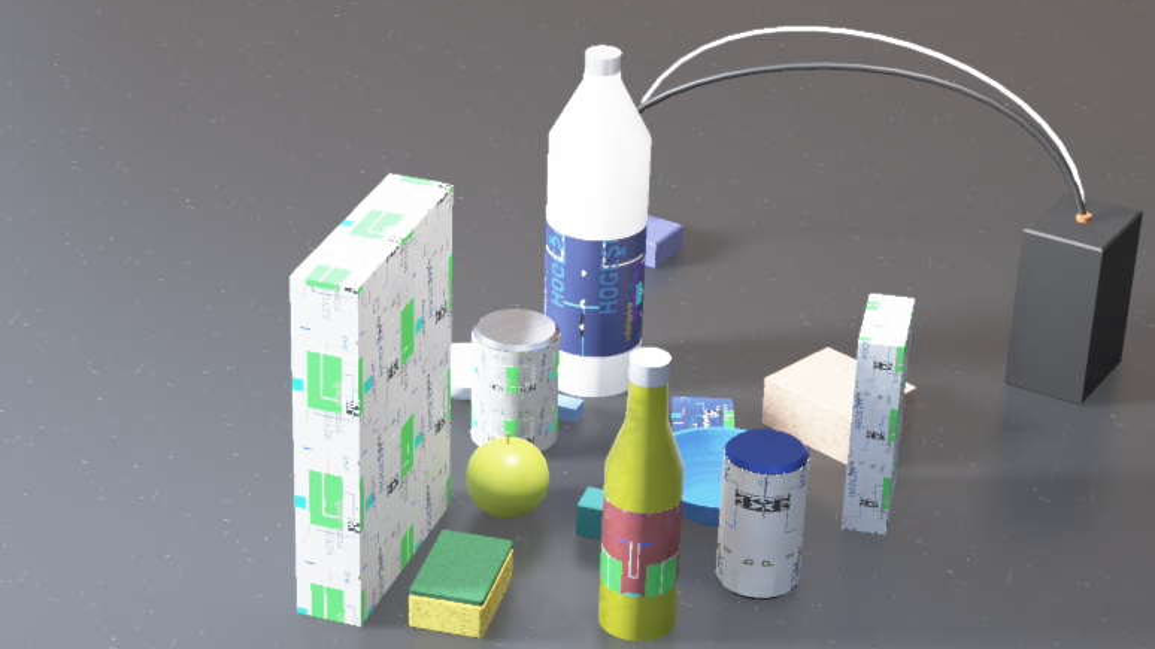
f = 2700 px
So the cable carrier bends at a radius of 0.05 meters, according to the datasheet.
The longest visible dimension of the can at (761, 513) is 0.13 meters.
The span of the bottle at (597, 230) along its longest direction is 0.32 meters.
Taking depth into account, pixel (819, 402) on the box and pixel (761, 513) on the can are 0.25 meters apart.
